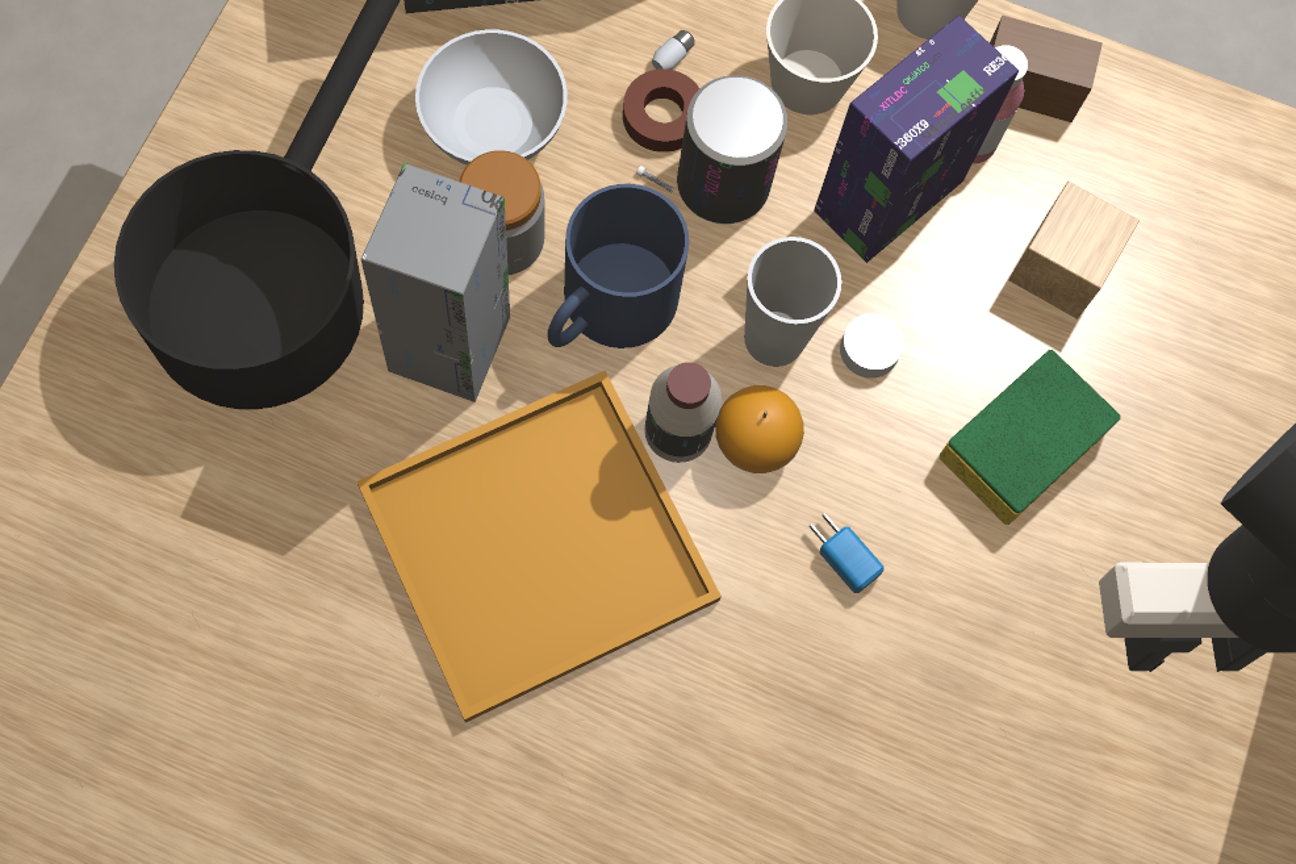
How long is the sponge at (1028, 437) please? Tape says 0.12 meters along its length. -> 0.12 meters
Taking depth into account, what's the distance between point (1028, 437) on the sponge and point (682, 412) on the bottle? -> Around 0.26 meters
